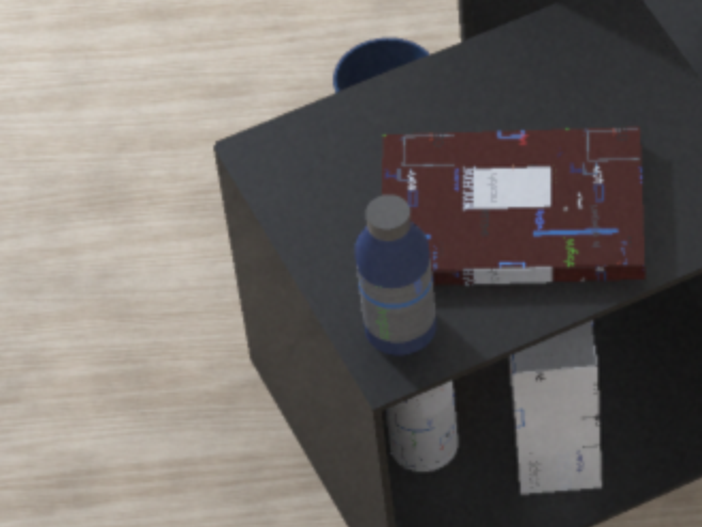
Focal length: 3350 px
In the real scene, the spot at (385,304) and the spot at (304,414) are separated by 0.28m, point to point.
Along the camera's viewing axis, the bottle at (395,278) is 2.3m out.
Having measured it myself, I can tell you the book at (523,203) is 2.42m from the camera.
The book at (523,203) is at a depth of 2.42m.
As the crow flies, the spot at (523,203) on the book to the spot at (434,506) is 0.3m.
